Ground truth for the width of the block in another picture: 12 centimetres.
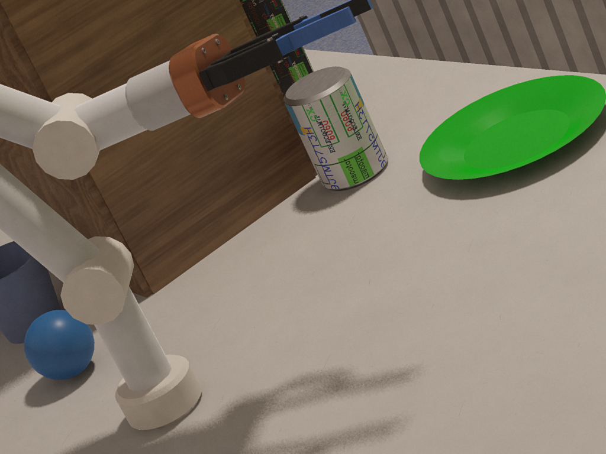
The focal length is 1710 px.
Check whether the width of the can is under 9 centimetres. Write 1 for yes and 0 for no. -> 1
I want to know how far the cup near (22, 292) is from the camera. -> 172 centimetres
